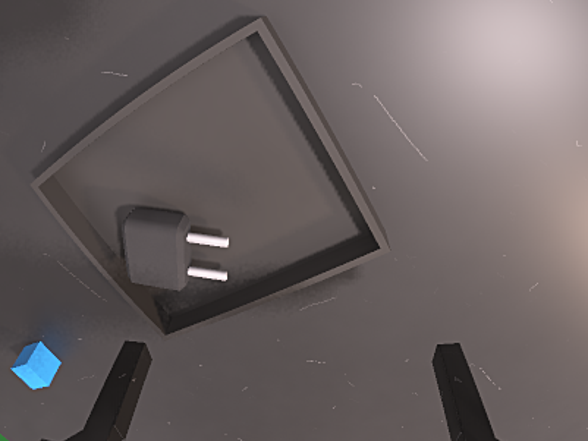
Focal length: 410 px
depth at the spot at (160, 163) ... 17 cm.
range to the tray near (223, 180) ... 17.3 cm.
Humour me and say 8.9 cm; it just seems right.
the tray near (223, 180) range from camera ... 17.3 cm.
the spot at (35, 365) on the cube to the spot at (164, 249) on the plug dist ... 16.2 cm.
